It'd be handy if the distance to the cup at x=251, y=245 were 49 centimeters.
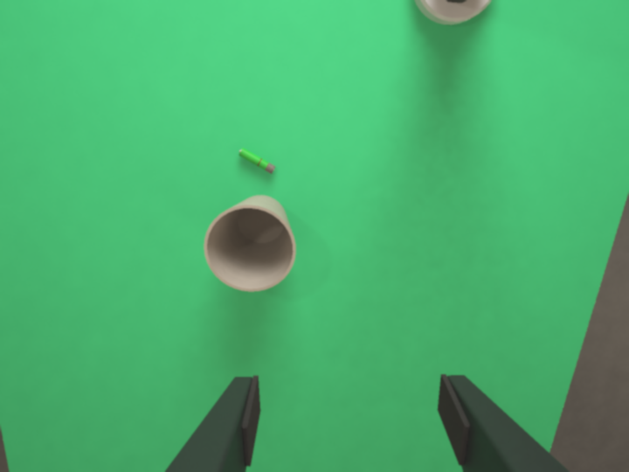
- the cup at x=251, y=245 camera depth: 51 centimeters.
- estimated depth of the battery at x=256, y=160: 48 centimeters.
